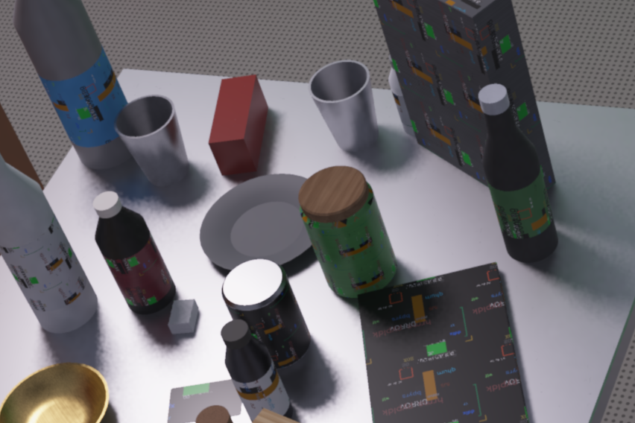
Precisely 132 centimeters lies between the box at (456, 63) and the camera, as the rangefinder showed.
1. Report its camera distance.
132 centimeters
